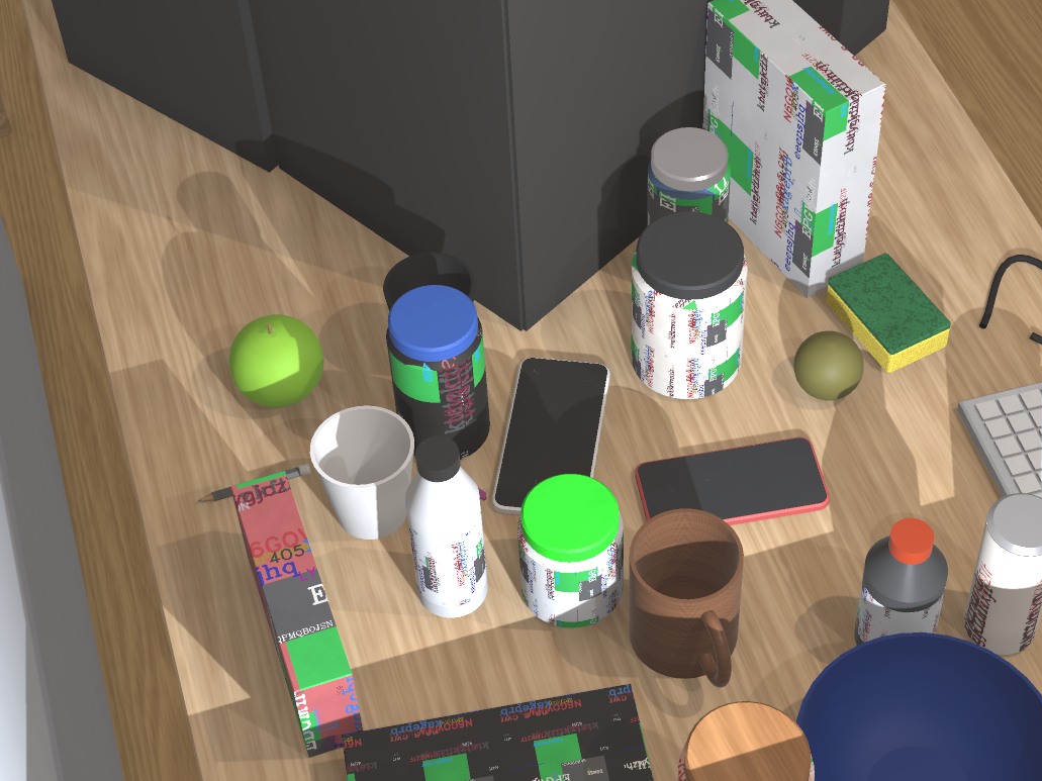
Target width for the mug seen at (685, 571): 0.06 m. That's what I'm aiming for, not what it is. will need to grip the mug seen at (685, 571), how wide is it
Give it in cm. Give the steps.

Depth ≈ 142.4 cm
Opposite edges: (629, 592), (740, 601)
Span in pixels = √((740 - 629)² + (601 - 592)²) = 111 px
Focal length ≈ 2050 px
Real span = depth × span in pixels / focal length = 142.4 × 111 / 2050 = 7.7 cm
